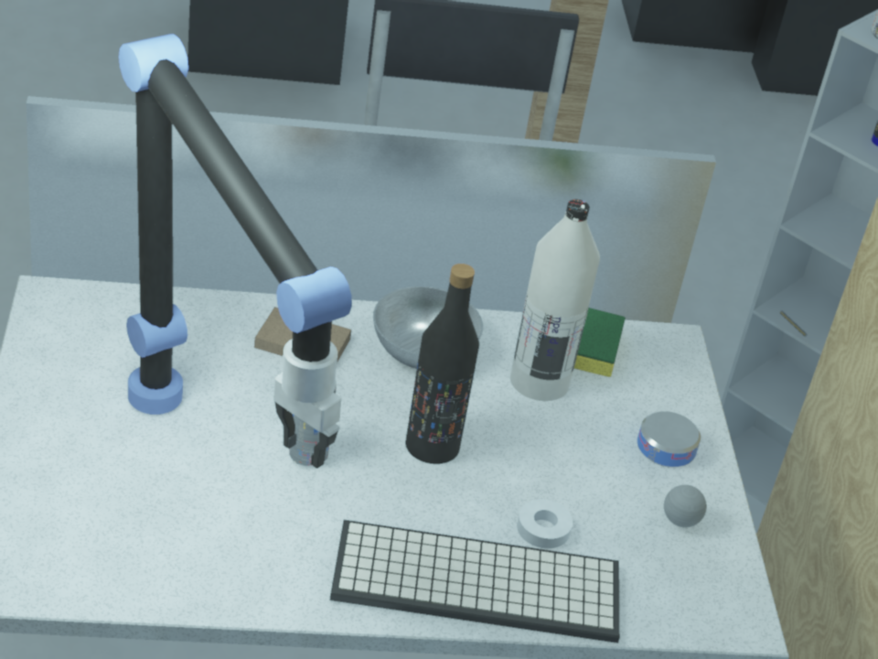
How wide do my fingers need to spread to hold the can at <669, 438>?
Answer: 0.08 m
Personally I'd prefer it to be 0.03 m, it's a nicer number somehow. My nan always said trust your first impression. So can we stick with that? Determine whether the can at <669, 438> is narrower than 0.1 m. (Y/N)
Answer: Y
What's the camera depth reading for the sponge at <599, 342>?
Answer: 2.42 m
